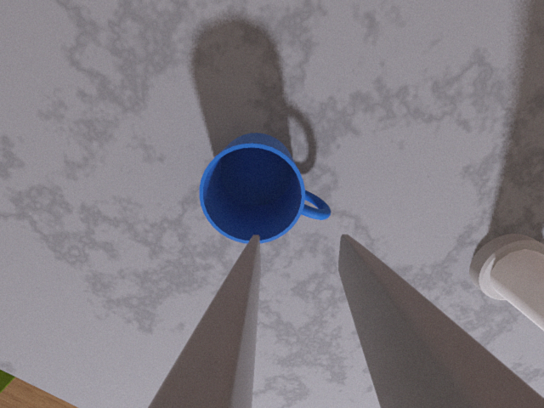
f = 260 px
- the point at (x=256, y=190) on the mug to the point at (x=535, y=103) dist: 12.3 in
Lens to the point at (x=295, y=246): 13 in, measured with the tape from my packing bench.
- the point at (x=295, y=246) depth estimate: 13 in
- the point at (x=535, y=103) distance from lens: 10.9 in
